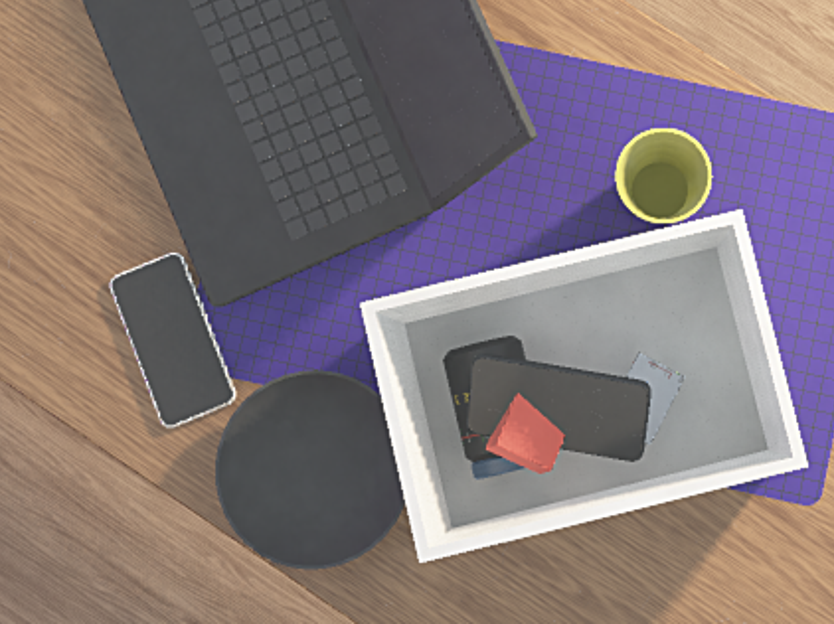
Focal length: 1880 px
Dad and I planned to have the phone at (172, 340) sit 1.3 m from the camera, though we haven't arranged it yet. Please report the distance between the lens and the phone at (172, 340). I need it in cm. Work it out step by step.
True size ≈ 14.2 cm
Edges: (143, 265), (202, 416)
Size in the image = sqrt((202 - 143)^2 + (416 - 265)^2) = 162 px
Depth = focal length * true size / size in the image = 1880 * 14.2 / 162 = 164.8 cm
